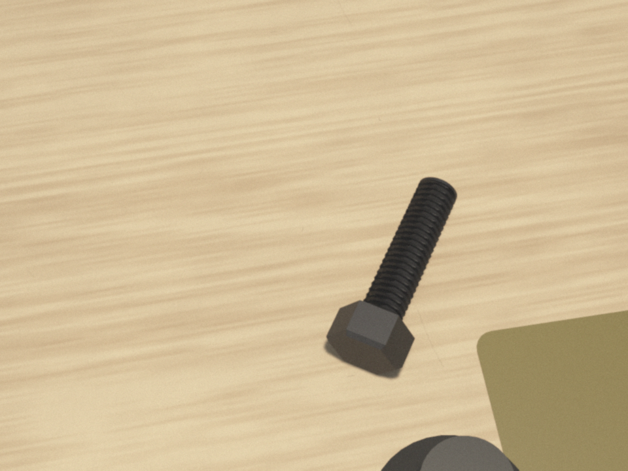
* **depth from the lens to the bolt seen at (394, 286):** 19.5 inches
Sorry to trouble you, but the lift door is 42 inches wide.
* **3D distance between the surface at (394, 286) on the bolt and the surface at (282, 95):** 5.3 inches
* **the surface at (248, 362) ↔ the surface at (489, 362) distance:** 4.3 inches
